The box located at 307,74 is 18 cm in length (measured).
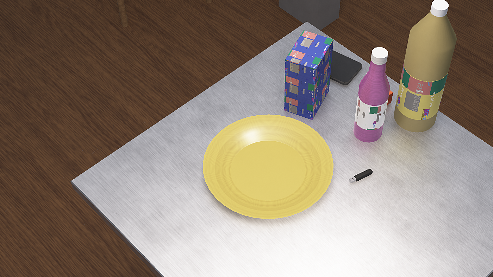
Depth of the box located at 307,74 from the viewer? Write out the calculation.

Physical size ≈ 18.0 cm (from the question)
Edge pixels: (303, 116), (310, 32)
Size in pixels = √((310 − 303)² + (116 − 32)²) = 84 px
Focal length ≈ 750 px
Distance = focal length × physical size ÷ size in pixels = 750 × 18.0 ÷ 84 = 160.7 cm
